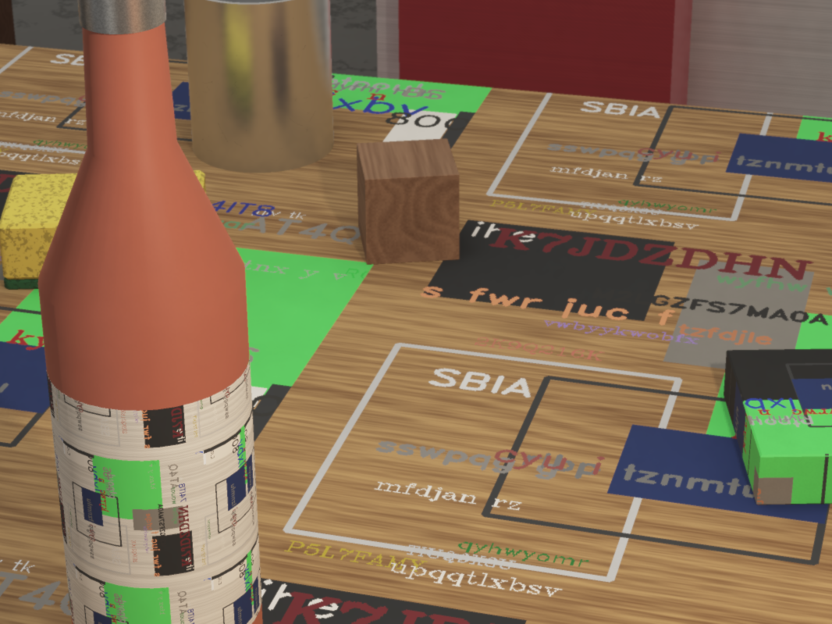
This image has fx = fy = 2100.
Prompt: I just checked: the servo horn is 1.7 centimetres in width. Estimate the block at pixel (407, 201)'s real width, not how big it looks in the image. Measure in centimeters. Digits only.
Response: 5.7

